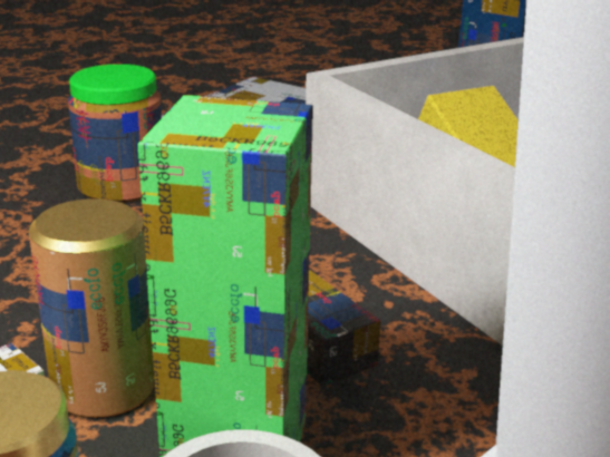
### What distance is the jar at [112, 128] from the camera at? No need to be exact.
That's 80 cm.

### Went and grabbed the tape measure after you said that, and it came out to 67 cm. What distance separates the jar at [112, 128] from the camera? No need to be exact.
67 cm from the camera.

